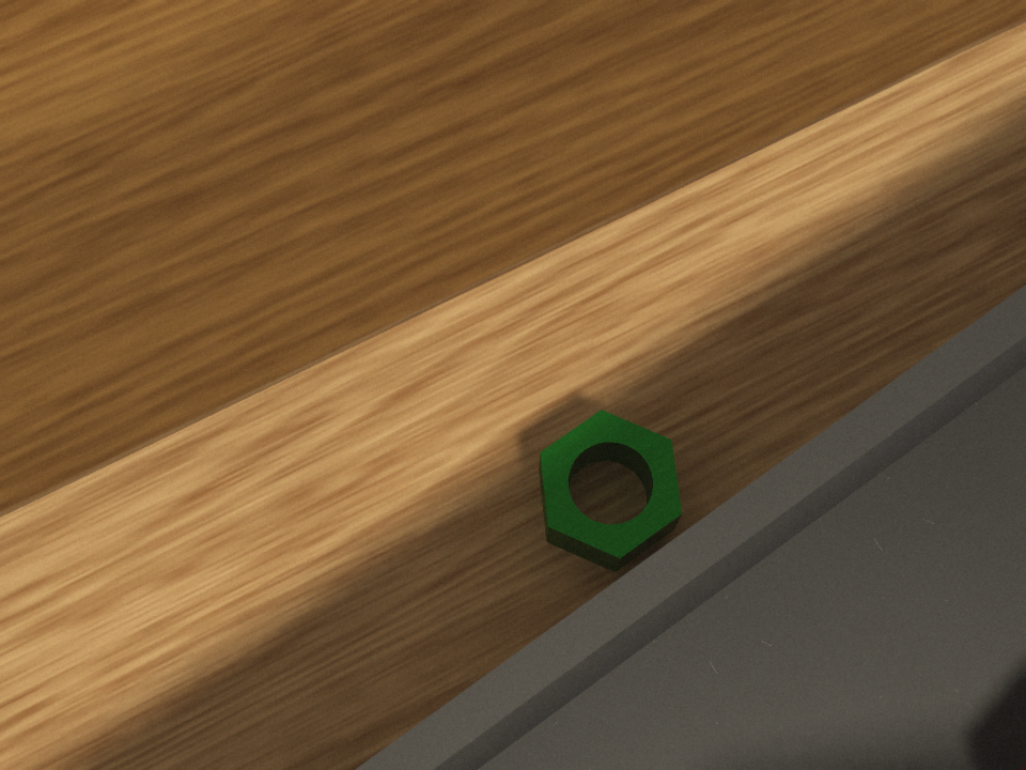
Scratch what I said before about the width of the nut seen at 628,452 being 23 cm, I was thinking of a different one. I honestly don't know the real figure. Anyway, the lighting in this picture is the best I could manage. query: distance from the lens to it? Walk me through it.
Physical size ≈ 3.6 cm
Opposite edges: (539, 461), (678, 521)
Size in pixels = √((678 − 539)² + (521 − 461)²) = 151 px
Focal length ≈ 1490 px
Depth = focal length × physical size ÷ size in pixels = 1490 × 3.6 ÷ 151 = 35.5 cm
